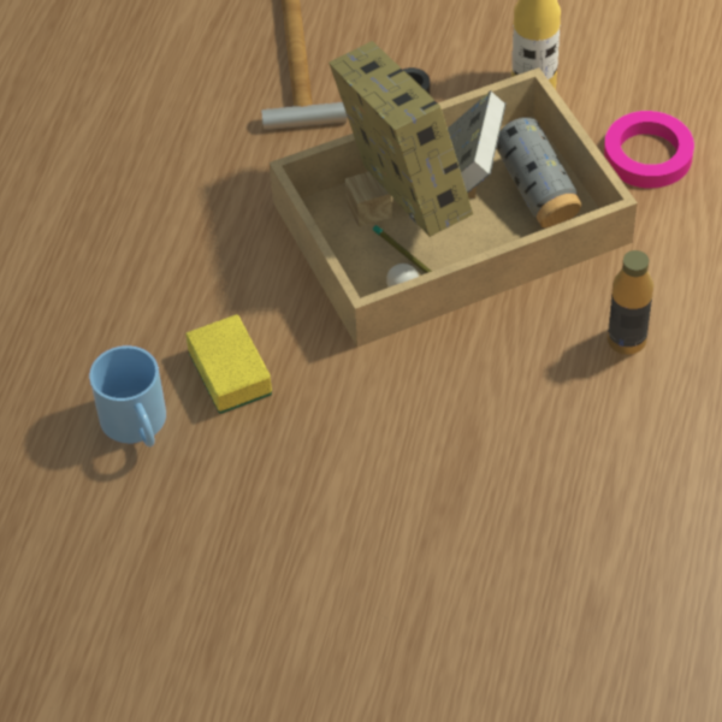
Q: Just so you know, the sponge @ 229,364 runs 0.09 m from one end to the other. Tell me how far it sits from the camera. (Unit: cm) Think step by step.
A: Actual size ≈ 9.0 cm, as given
Opposite edges: (209, 325), (249, 403)
Size in pixels = √((249 − 209)² + (403 − 325)²) = 88 px
Focal length ≈ 2060 px
Depth = focal length × actual size ÷ size in pixels = 2060 × 9.0 ÷ 88 = 210.7 cm
